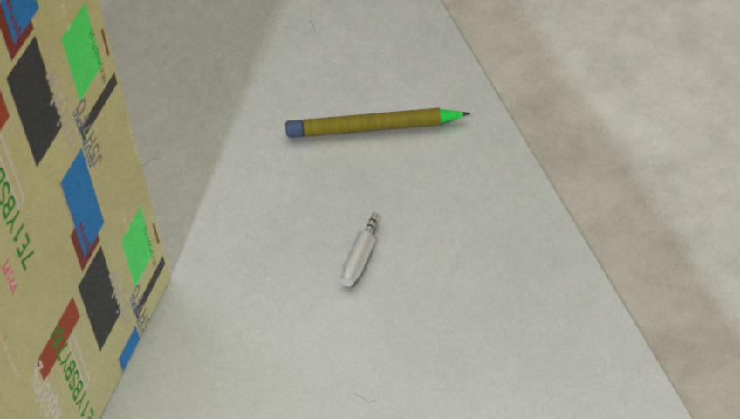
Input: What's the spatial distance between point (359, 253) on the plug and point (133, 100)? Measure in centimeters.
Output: 15.6 centimetres.
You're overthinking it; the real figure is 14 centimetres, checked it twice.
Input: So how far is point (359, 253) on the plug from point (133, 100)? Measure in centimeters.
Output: 14 centimetres.
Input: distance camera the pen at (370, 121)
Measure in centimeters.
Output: 60 centimetres.
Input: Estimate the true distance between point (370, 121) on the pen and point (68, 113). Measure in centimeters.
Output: 17.9 centimetres.
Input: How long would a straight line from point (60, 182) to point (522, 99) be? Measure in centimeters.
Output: 99.1 centimetres.
